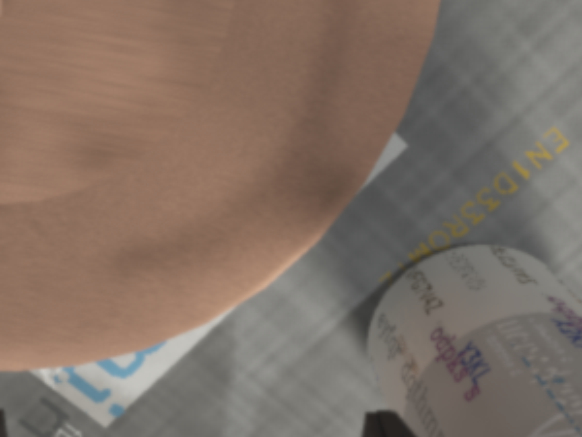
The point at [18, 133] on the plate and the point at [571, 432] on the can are 16.1 cm apart.
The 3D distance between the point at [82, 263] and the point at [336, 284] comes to 8.2 cm.
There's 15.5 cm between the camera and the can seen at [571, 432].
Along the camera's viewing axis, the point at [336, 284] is 24.1 cm out.
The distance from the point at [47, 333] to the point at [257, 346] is 6.8 cm.
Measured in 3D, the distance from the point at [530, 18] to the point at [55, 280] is 15.4 cm.
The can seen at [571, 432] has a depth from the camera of 15.5 cm.
